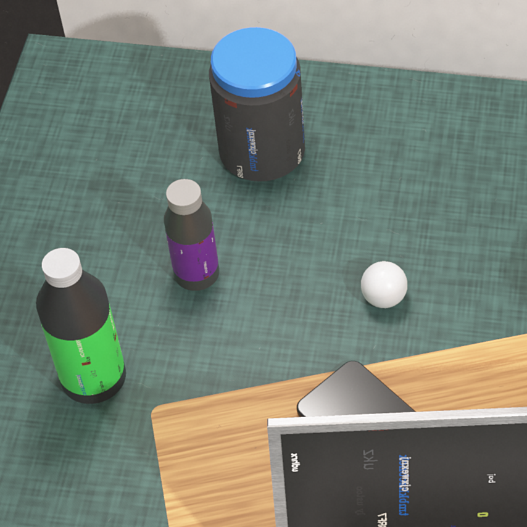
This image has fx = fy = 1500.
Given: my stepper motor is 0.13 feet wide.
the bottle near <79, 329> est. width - 0.2 feet.
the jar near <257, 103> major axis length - 0.5 feet.
